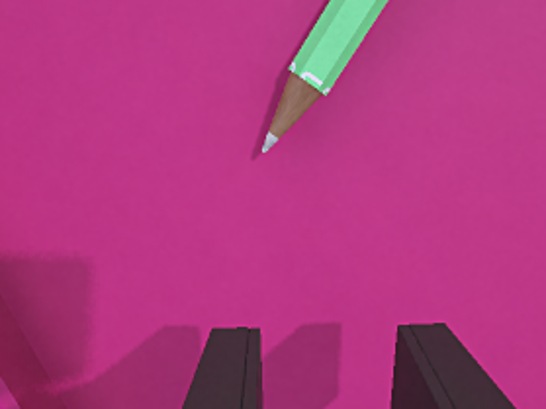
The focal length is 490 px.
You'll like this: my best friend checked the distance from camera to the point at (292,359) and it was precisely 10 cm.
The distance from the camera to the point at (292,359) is 10 cm.
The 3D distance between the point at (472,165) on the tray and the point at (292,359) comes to 5.2 cm.
